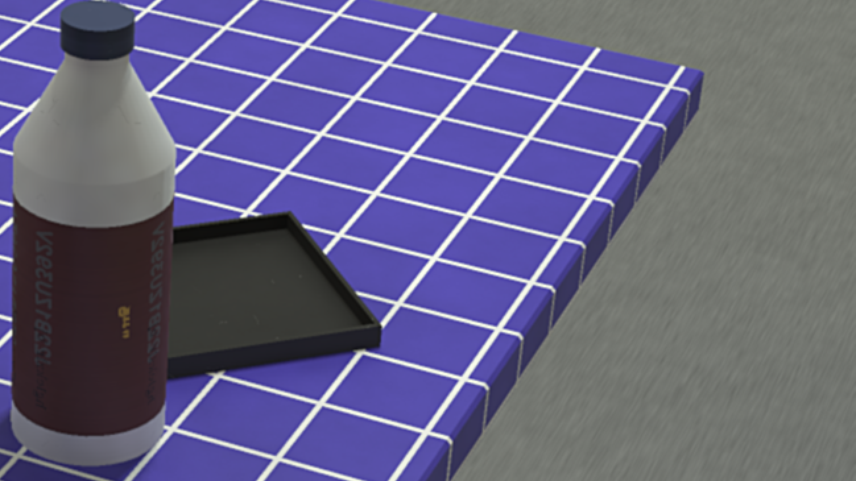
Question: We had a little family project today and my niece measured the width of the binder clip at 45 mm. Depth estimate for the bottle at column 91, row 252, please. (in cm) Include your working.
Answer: Actual size ≈ 6.6 cm
Edges: (12, 231), (171, 234)
Size in pixels = sqrt((171 - 12)^2 + (234 - 231)^2) = 159 px
Focal length ≈ 2620 px
Distance = focal length * actual size / size in pixels = 2620 * 6.6 / 159 = 108.8 cm
